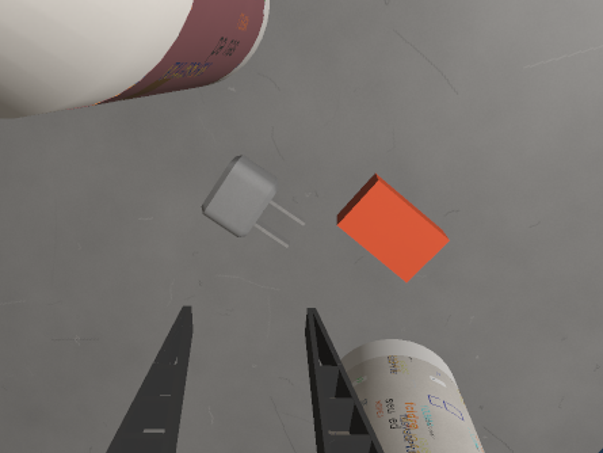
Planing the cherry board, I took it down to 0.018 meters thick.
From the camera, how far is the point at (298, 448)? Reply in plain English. The point at (298, 448) is at a depth of 0.28 meters.
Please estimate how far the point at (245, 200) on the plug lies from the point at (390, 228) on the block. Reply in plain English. The Euclidean distance from the point at (245, 200) on the plug to the point at (390, 228) on the block measures 0.063 meters.
